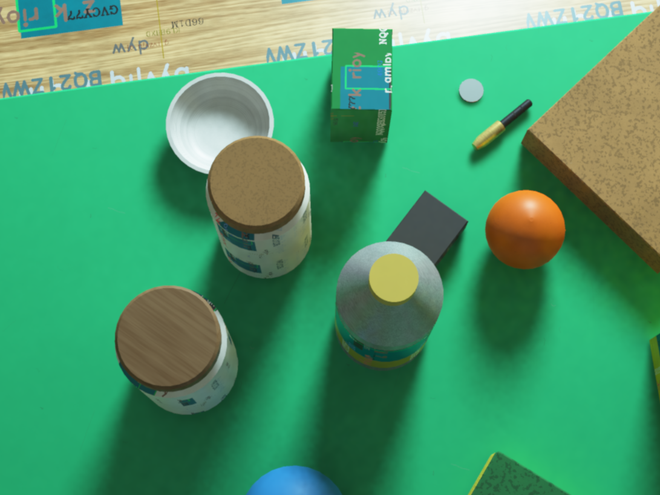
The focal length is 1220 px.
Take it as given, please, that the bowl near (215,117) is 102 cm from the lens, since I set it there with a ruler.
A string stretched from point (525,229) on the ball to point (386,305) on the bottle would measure 17 cm.
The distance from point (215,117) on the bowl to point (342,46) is 13 cm.
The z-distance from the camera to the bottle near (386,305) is 83 cm.
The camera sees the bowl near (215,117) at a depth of 102 cm.
